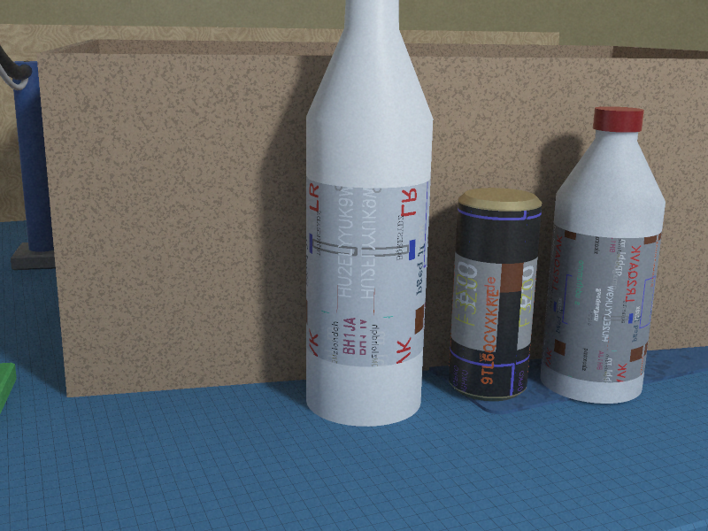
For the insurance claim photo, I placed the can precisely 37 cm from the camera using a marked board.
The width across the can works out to 3.7 cm.
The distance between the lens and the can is 37 cm.
